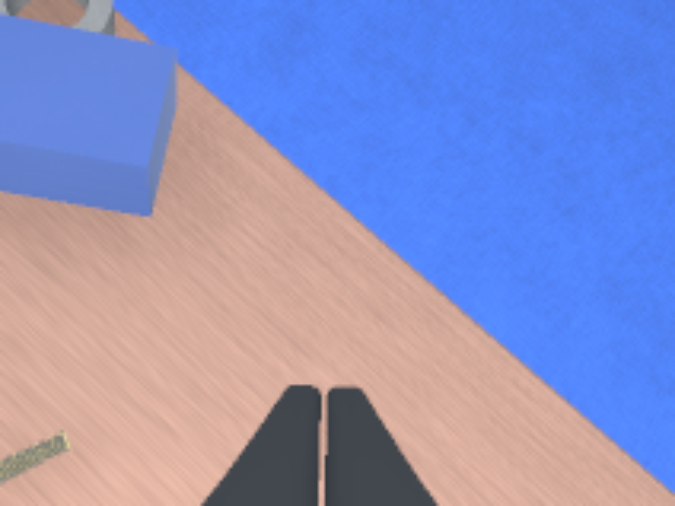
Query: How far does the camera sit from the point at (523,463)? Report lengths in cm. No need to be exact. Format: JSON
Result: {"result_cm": 34}
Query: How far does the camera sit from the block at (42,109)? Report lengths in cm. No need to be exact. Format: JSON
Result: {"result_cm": 31}
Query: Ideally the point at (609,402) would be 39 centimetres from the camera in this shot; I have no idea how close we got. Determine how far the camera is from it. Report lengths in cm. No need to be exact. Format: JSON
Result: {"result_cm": 103}
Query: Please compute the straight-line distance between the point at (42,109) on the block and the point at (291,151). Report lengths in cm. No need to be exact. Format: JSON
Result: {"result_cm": 77}
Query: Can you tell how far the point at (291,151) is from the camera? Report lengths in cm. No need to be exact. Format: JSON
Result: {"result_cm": 108}
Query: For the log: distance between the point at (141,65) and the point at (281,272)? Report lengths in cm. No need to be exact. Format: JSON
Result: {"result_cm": 9}
